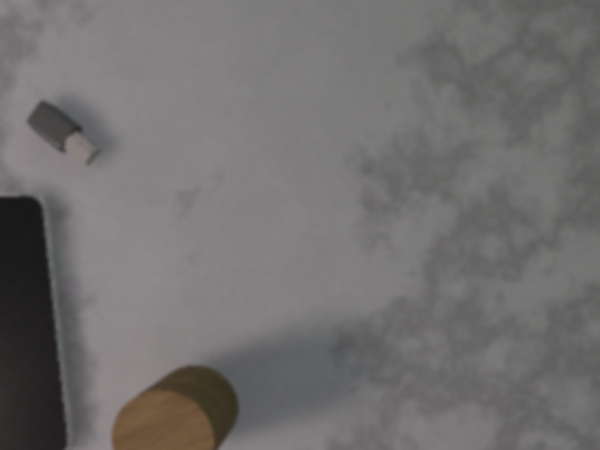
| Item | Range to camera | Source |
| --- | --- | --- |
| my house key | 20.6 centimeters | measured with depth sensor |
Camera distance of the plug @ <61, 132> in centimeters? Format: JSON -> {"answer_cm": 37.2}
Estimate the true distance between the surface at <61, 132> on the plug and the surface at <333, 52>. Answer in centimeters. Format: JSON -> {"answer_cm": 15.6}
